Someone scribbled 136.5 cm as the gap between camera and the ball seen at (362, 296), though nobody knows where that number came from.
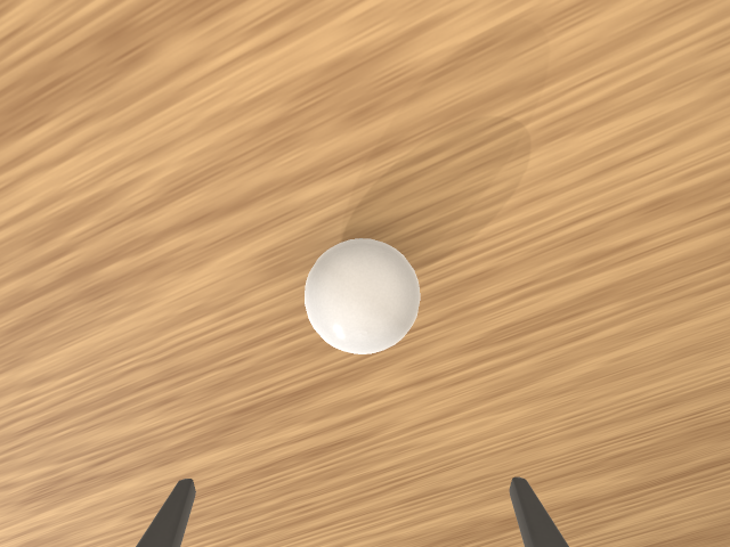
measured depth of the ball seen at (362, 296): 15.9 cm
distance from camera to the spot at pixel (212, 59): 15.4 cm
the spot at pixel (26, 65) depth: 15.3 cm
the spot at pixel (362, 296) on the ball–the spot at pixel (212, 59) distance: 8.4 cm
